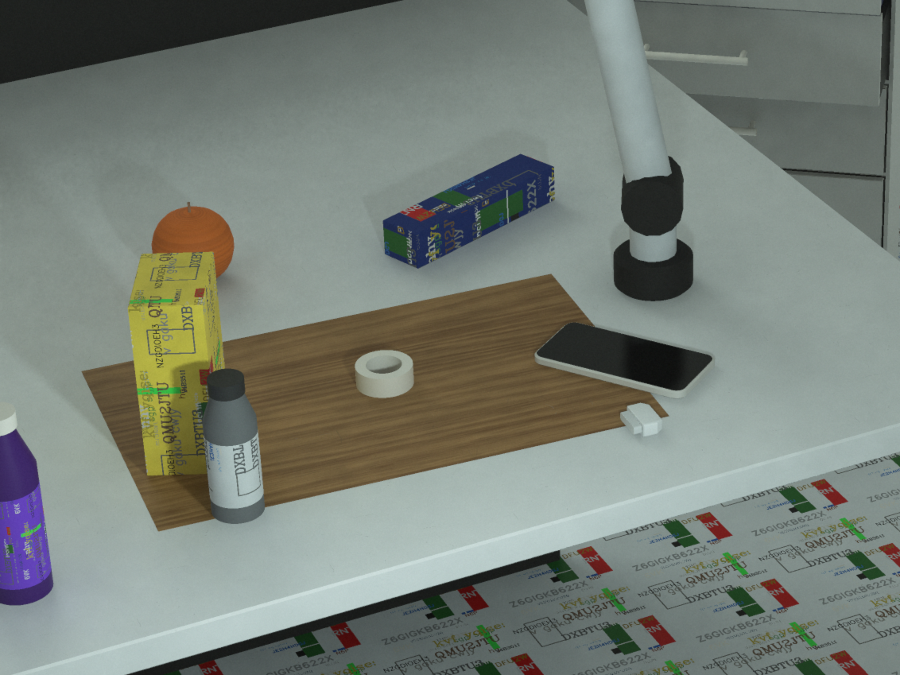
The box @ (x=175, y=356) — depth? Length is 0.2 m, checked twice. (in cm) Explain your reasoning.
True size = 20.0 cm (your figure)
Edges: (168, 253), (189, 474)
Apparent size = sqrt((189 - 168)^2 + (474 - 253)^2) = 222 px
Focal length ≈ 2800 px
Depth = focal length * true size / apparent size = 2800 * 20.0 / 222 = 252.3 cm
